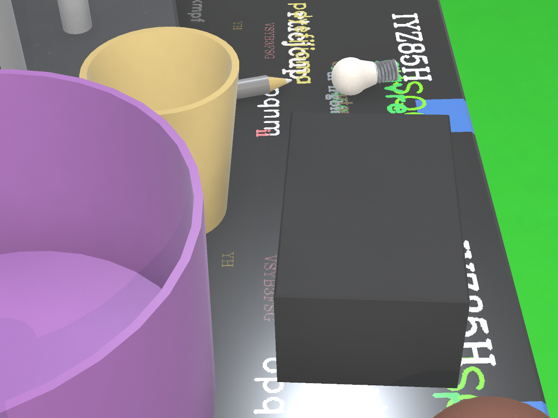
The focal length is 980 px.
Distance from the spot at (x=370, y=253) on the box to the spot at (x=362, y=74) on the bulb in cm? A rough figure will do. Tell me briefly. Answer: approx 17 cm
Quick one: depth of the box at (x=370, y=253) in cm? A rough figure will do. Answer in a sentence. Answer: I'd estimate 36 cm.
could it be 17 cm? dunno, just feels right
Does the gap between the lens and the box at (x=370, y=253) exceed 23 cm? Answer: Yep
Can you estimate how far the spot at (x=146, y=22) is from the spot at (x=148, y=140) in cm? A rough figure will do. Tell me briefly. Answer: 21 cm or so.
